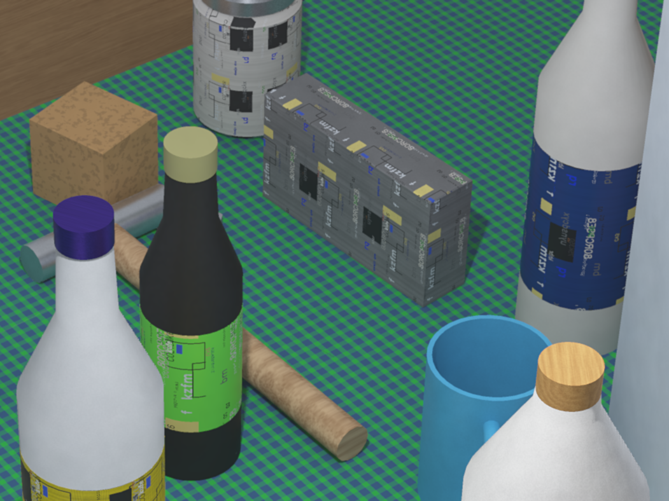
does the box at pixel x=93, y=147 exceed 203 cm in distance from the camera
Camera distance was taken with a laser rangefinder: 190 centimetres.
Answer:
no
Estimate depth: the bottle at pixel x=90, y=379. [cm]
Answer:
144 cm
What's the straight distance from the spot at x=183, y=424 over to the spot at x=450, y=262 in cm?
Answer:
28 cm
